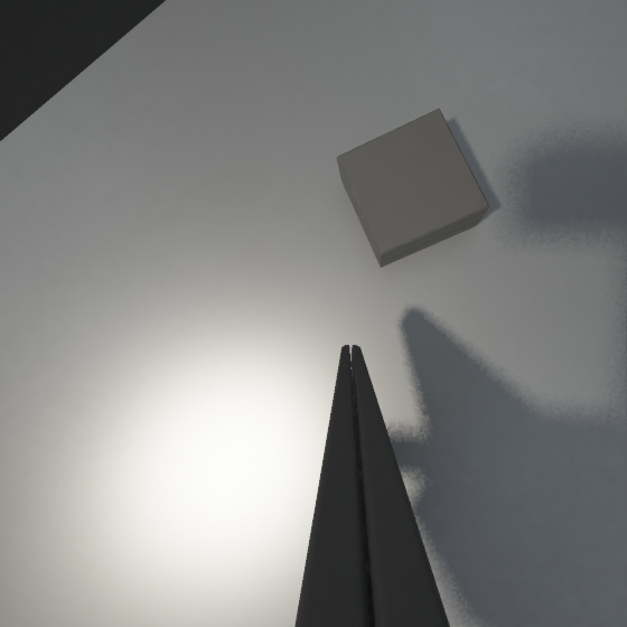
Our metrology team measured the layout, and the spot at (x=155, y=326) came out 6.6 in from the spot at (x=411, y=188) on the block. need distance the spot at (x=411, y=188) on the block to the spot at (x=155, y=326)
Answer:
6.6 in
